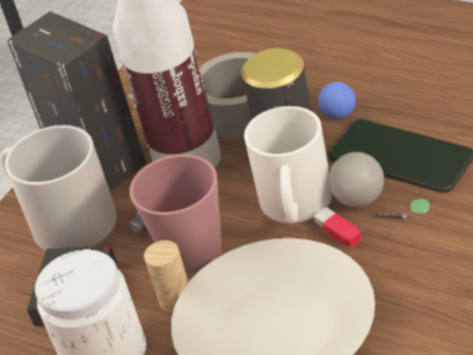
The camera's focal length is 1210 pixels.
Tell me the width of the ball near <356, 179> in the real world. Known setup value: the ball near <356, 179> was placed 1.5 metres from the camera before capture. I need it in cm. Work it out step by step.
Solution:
Depth ~ 150.0 cm (from the question)
Endpoints: (329, 179), (383, 179)
Apparent span = 383 - 329 = 54 px
Real span = depth * apparent span / focal length = 150.0 * 54 / 1210 = 6.7 cm
